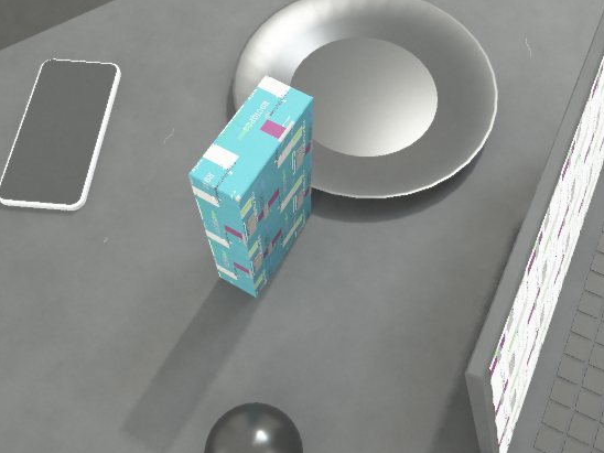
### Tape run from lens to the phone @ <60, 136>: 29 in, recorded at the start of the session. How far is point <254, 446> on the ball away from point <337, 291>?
7.9 in

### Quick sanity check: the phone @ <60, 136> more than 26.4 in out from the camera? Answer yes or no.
yes

